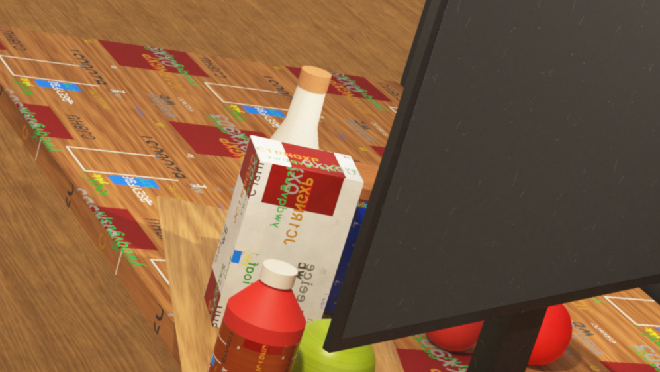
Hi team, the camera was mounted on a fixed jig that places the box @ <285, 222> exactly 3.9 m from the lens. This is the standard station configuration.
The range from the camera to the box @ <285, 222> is 3.9 m.
